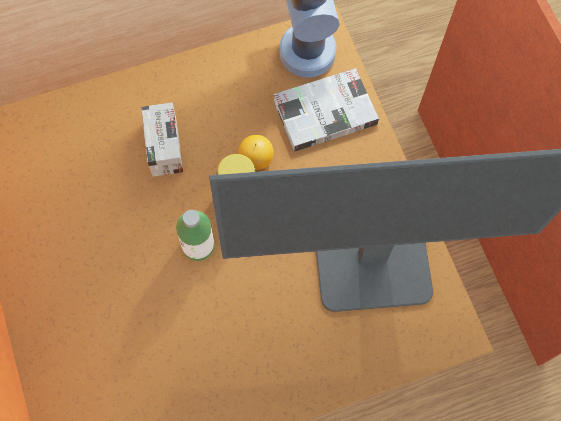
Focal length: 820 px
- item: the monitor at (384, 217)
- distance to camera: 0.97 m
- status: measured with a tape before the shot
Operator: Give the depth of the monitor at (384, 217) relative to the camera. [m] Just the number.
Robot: 0.97
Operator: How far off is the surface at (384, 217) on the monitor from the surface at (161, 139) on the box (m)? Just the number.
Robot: 0.37
